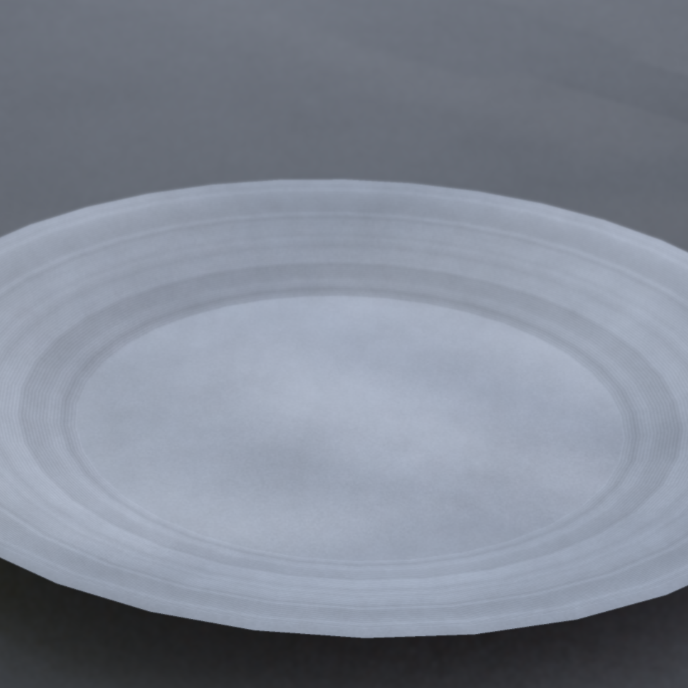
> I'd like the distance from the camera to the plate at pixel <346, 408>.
45.6 centimetres
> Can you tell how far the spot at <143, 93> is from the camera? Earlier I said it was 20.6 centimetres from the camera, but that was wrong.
69.7 centimetres
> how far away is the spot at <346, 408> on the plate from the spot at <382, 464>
3 centimetres
